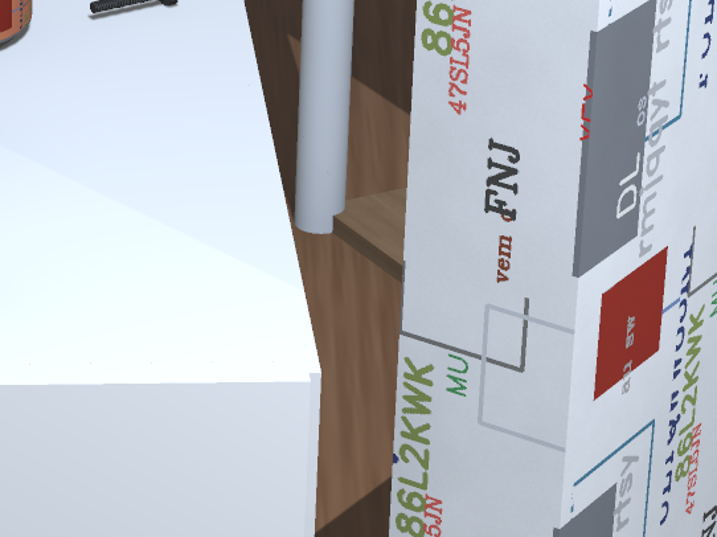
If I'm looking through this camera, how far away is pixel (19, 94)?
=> 1162 millimetres.
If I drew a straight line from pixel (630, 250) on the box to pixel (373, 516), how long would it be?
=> 278 millimetres.
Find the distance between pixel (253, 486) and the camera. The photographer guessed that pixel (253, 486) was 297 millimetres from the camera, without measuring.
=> 1004 millimetres.
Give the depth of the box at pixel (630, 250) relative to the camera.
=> 1003 millimetres.
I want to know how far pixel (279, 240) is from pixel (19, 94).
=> 131 millimetres.
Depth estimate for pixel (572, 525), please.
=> 1019 millimetres.
